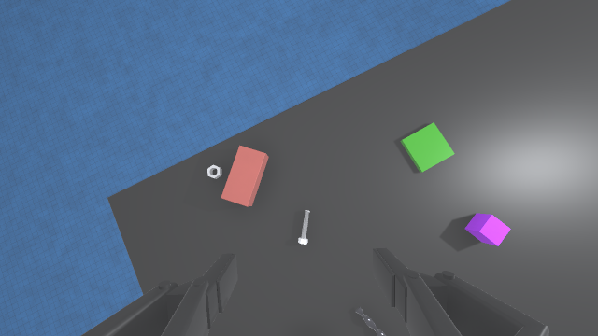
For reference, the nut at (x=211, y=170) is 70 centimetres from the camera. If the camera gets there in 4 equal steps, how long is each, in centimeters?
17.5 centimetres
